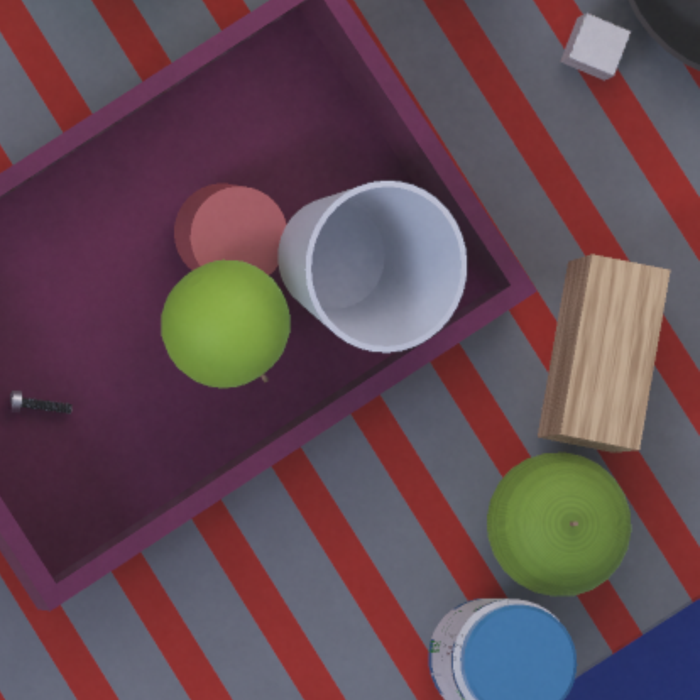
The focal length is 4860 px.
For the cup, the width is 0.09 meters.
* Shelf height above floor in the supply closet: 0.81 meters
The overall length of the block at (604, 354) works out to 0.1 meters.
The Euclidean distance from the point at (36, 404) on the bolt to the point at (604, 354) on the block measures 0.3 meters.
